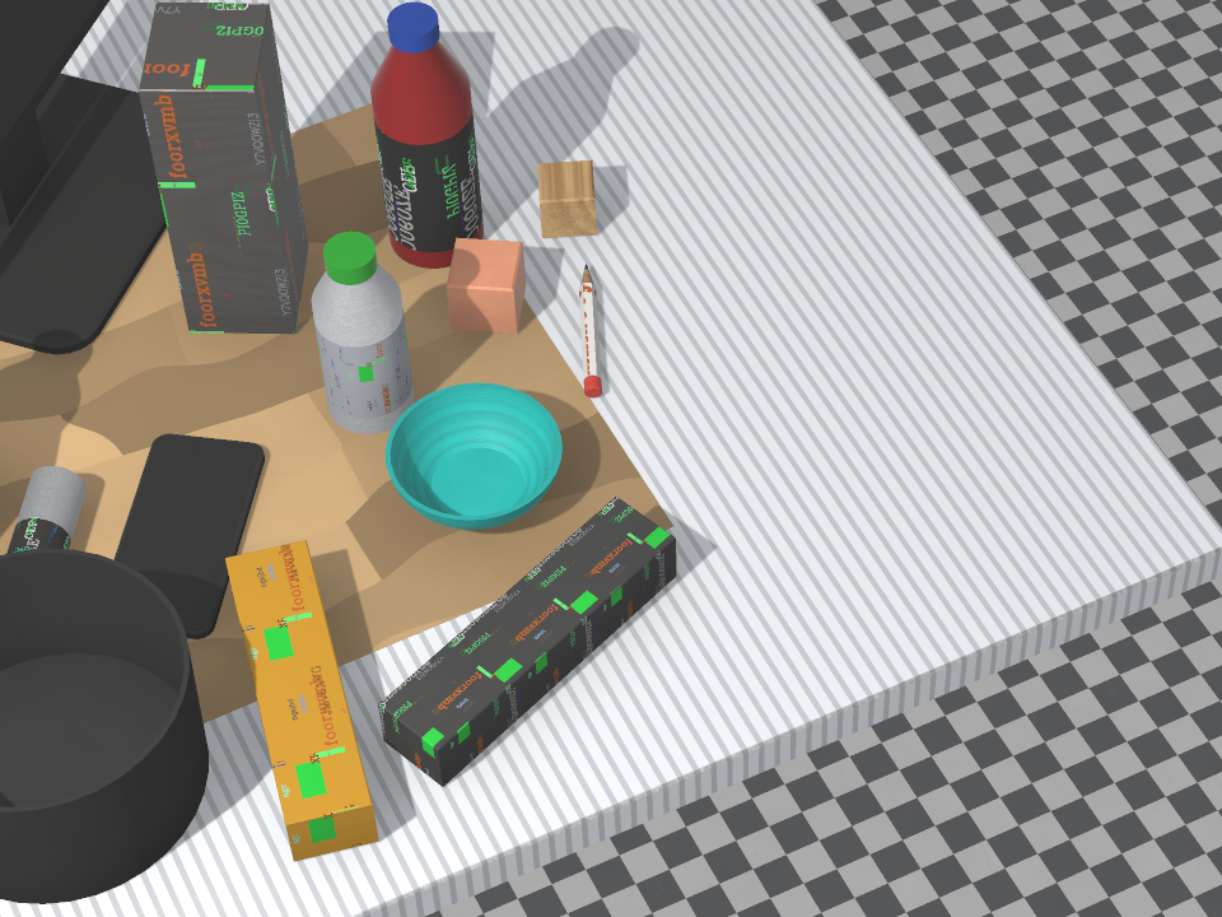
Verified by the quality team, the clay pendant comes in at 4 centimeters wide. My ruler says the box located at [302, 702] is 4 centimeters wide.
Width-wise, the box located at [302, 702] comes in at 4 centimeters.
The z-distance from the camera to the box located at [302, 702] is 144 centimeters.
